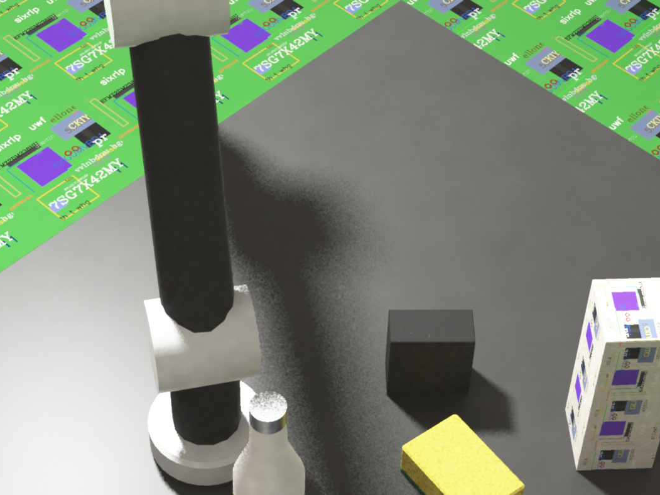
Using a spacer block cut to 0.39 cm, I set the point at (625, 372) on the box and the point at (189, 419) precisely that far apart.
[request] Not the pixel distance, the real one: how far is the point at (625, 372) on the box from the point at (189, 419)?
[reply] 0.39 cm can't be right. It looks like about 0.39 m.
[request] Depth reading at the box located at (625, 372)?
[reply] Close to 1.44 m.
